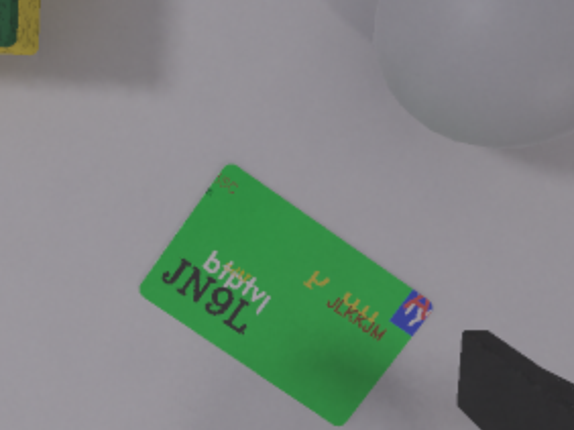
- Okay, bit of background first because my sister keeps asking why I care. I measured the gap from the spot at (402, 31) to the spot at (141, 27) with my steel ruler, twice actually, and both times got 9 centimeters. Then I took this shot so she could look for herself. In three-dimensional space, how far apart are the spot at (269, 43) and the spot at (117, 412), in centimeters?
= 15.1
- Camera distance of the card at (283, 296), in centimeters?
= 24.5
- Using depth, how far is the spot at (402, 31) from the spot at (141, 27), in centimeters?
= 9
